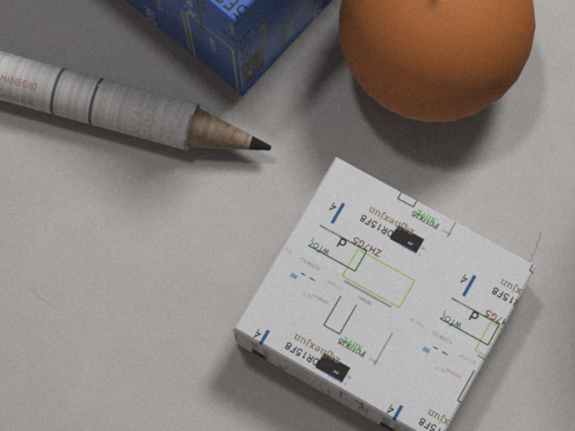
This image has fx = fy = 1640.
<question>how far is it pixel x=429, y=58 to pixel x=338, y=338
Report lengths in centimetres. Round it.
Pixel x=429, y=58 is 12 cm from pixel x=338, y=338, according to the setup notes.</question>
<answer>That's given as 12 cm.</answer>
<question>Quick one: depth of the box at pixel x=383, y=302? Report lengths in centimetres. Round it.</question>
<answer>It's 67 cm away.</answer>
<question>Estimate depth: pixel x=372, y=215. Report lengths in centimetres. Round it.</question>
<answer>68 cm from the camera.</answer>
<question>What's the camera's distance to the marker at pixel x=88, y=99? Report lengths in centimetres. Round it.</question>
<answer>That's 71 cm.</answer>
